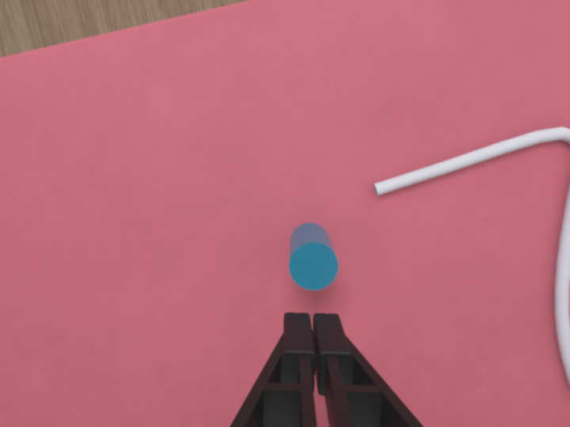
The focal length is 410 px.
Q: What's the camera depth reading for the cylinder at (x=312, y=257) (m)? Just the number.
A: 0.168
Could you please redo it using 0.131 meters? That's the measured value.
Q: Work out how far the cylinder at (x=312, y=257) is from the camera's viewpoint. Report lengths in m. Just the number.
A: 0.131
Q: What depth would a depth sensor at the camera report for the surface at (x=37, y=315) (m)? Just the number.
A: 0.175
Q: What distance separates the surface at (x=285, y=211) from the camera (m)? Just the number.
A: 0.165
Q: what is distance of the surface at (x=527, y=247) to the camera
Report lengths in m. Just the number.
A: 0.165
